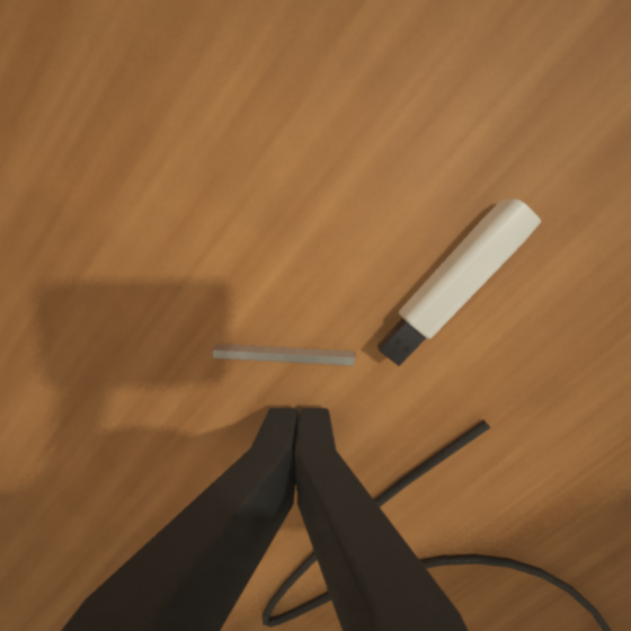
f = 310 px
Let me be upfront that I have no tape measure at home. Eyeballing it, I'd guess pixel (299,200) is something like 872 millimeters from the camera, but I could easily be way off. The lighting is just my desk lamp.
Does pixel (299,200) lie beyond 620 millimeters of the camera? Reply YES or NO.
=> NO.
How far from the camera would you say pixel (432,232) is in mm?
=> Around 90 millimeters.
